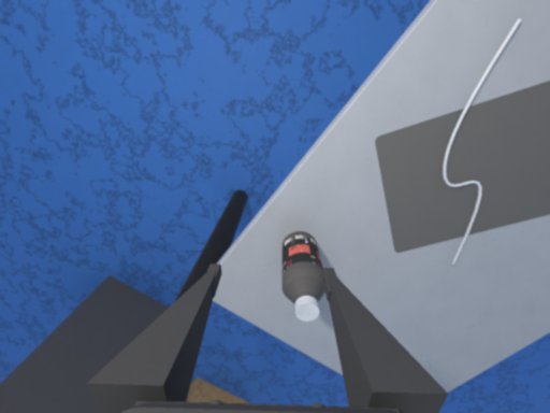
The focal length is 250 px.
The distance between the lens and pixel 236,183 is 54.5 inches.
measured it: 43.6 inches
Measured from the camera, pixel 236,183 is 43.6 inches away.
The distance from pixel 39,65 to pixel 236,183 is 34.2 inches.
